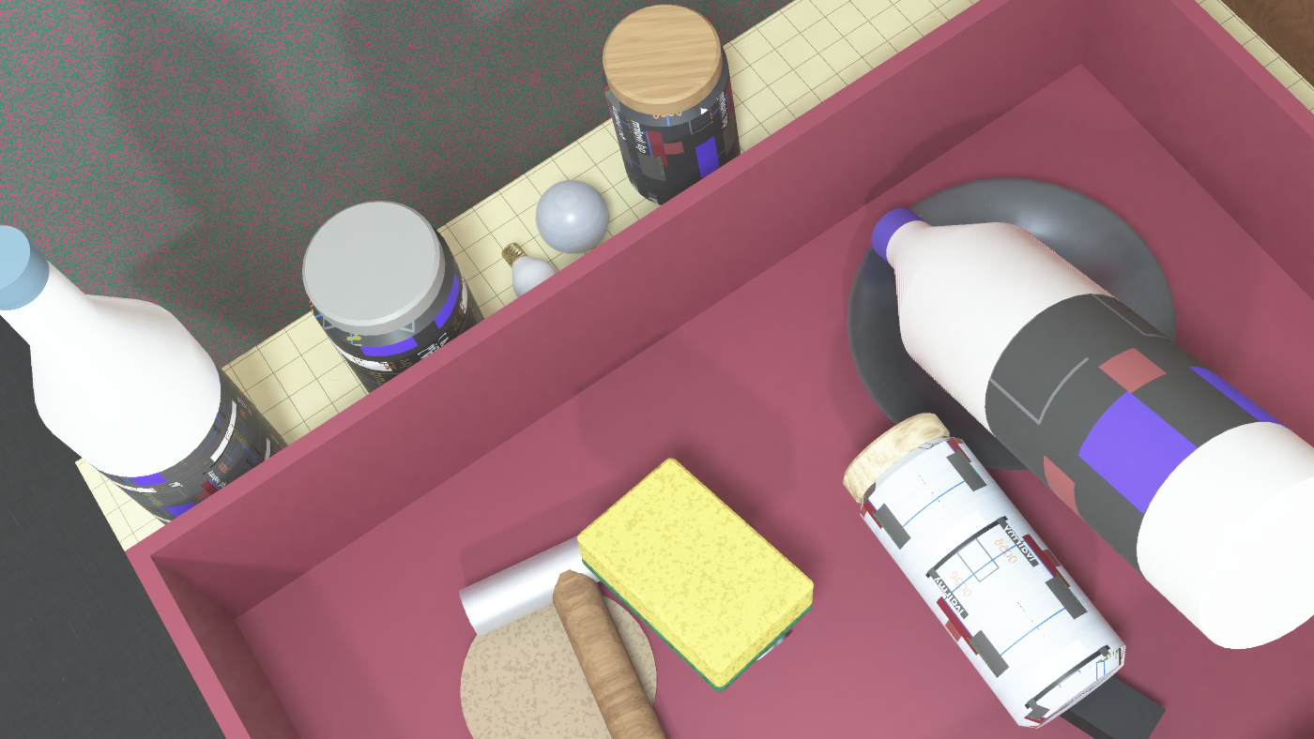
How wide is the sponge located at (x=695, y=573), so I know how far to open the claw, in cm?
around 6.7 centimeters
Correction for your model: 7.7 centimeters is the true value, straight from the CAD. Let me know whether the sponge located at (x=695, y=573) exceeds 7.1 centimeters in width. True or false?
true
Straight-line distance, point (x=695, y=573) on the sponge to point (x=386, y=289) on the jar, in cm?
around 23.3 centimeters
